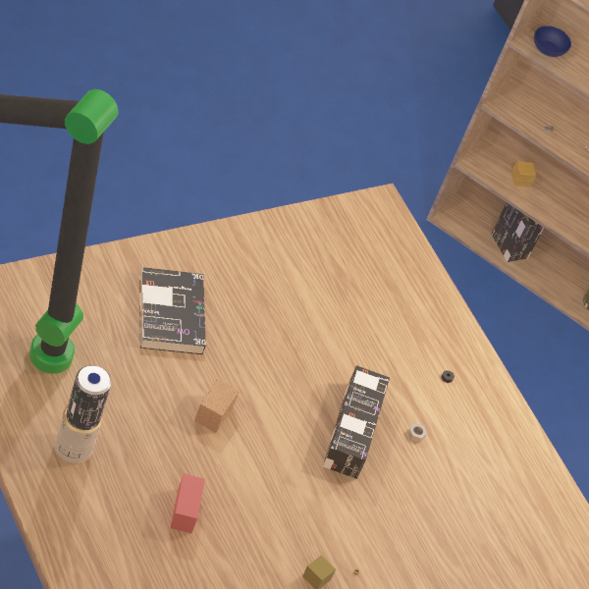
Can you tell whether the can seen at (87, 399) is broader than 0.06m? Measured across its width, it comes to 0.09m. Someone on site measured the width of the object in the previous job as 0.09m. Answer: Yes.
